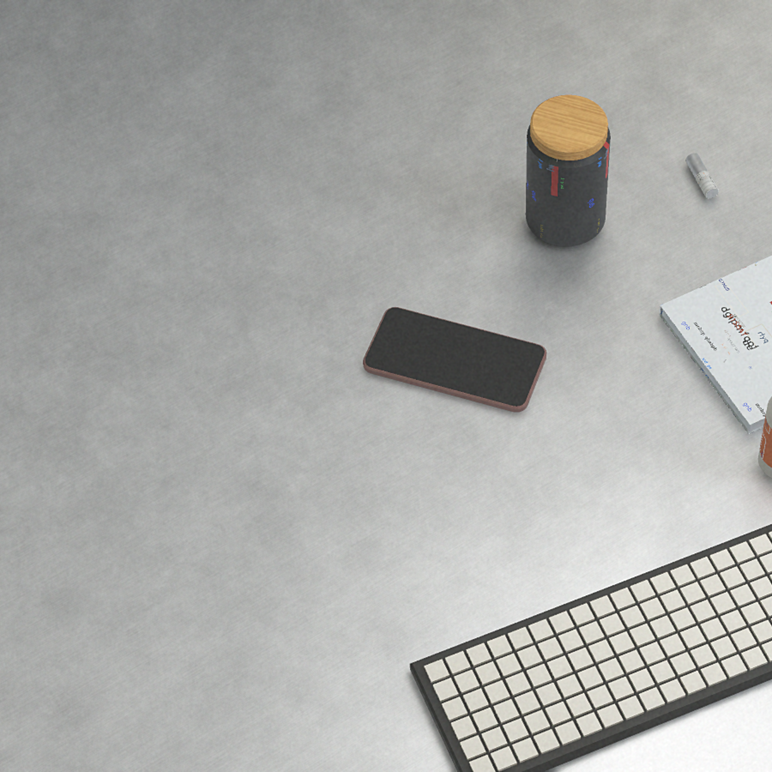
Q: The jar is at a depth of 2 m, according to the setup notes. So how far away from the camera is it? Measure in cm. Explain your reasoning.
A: Depth = 200.0 cm, as given
Answer: 200.0 cm
